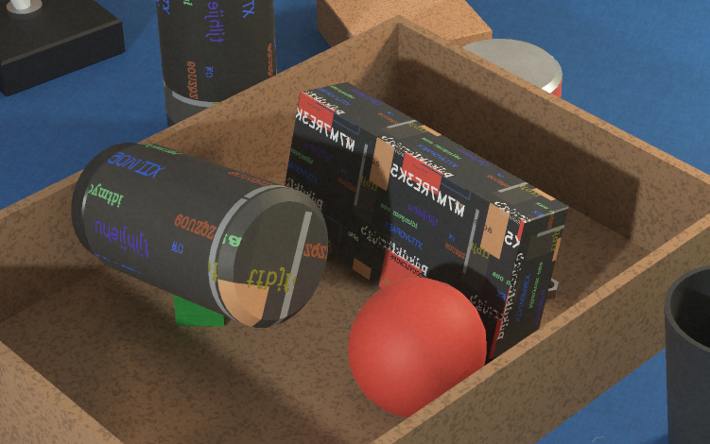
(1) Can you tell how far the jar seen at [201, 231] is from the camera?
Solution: approximately 933 mm
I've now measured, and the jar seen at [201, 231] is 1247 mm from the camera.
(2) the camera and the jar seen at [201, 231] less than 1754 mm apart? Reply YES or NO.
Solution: YES
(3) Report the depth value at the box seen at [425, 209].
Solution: approximately 1354 mm
